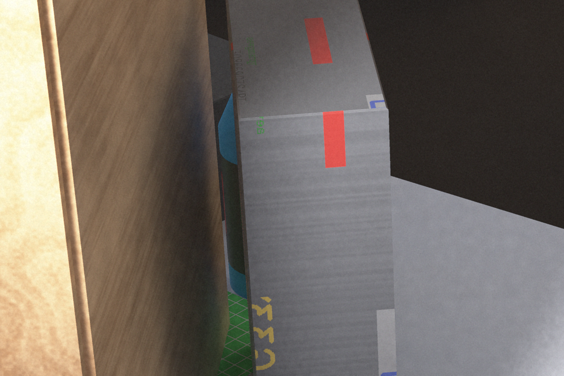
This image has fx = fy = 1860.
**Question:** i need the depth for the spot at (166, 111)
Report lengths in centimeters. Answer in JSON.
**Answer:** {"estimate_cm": 79.9}

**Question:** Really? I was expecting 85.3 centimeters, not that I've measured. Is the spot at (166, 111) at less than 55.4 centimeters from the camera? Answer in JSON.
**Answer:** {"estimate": false}

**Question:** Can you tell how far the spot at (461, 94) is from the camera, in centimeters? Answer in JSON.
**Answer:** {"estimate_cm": 349.2}

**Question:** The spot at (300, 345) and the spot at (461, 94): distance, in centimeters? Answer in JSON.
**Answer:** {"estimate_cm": 275}

